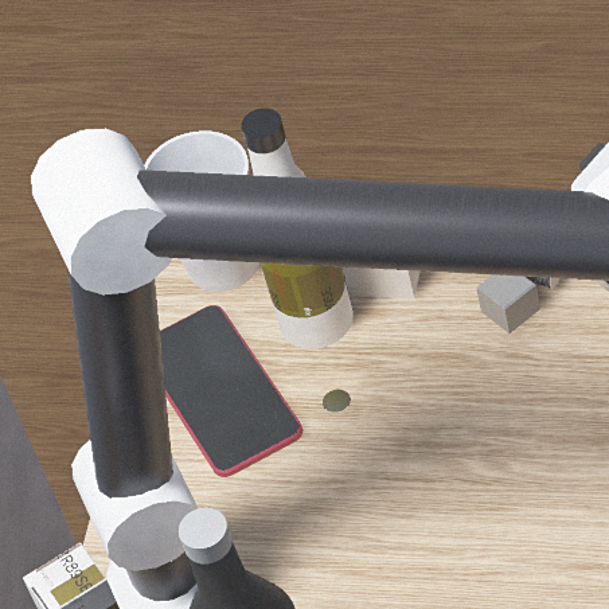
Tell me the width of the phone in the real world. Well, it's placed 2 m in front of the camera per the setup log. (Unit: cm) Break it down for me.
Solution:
Depth = 200.0 cm (your figure)
Endpoints: (179, 417), (260, 365)
Size in the image = √((260 − 179)² + (417 − 365)²) = 96 px
Focal length ≈ 2510 px
Physical size = depth × size in the image ÷ focal length = 200.0 × 96 ÷ 2510 = 7.6 cm
